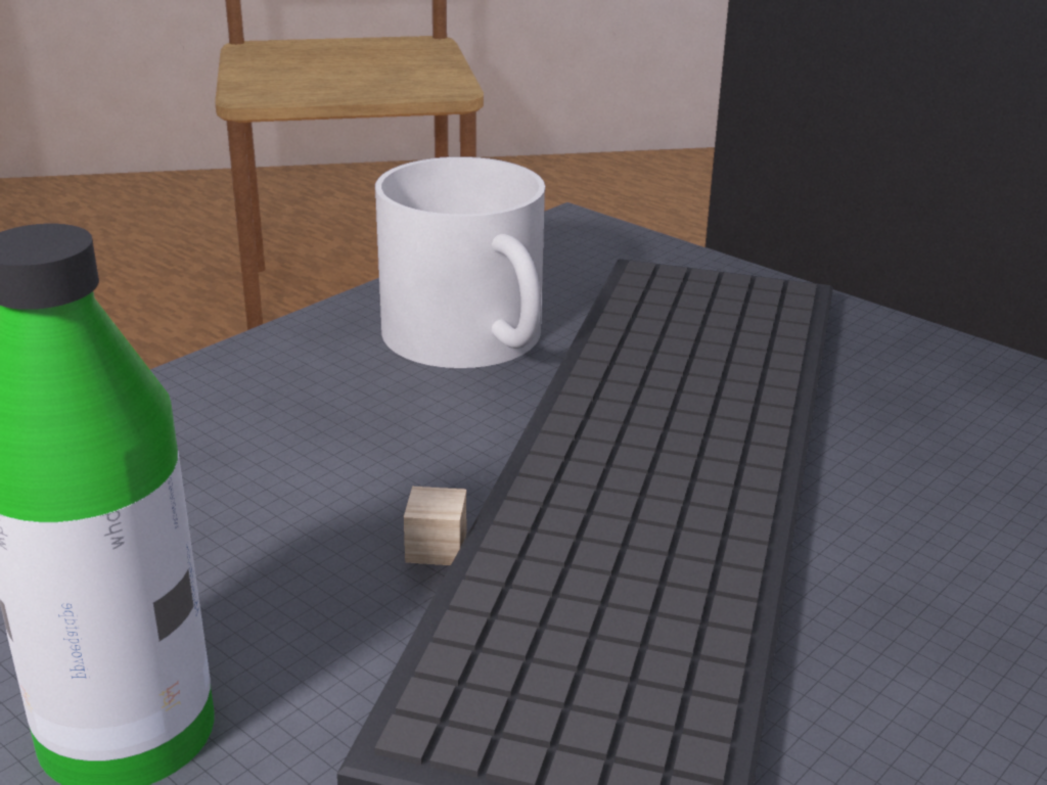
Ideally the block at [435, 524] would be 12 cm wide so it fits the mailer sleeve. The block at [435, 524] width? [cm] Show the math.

Depth ~ 51.2 cm
Edges: (404, 525), (465, 525)
Apparent span = 465 - 404 = 61 px
Focal length ~ 1260 px
Real span = depth * apparent span / focal length = 51.2 * 61 / 1260 = 2.5 cm
